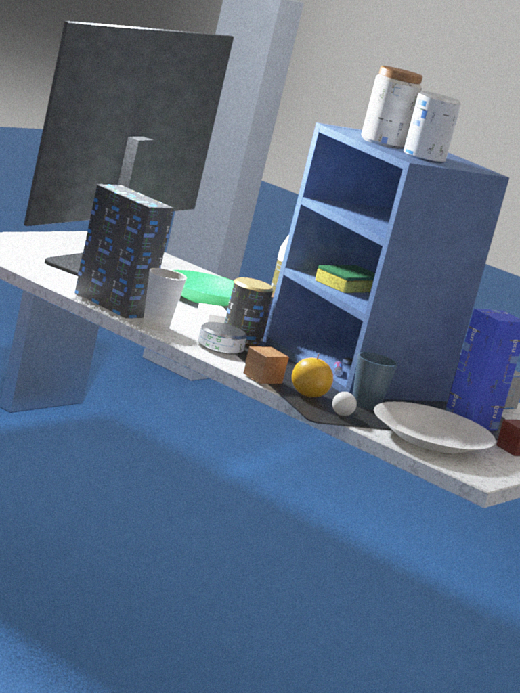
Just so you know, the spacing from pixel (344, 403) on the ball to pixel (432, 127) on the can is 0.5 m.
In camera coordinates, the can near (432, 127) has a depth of 2.78 m.
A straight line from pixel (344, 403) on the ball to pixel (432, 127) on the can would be 0.5 m long.
